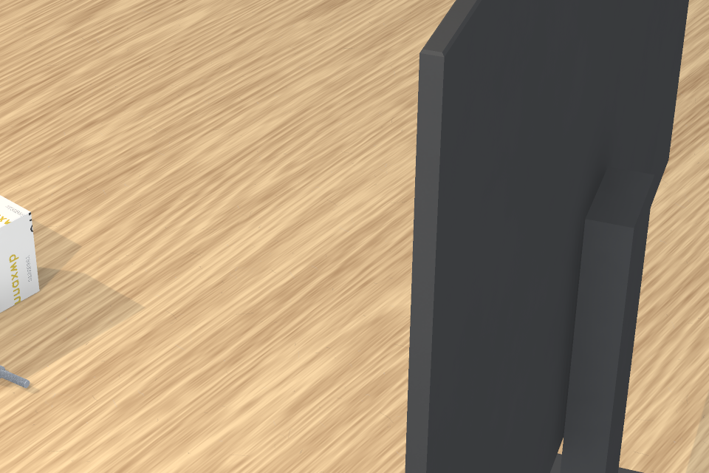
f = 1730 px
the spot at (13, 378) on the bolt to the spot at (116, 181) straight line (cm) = 27.8
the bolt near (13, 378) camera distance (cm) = 120.4
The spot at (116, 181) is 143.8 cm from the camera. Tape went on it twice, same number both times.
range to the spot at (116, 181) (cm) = 143.8
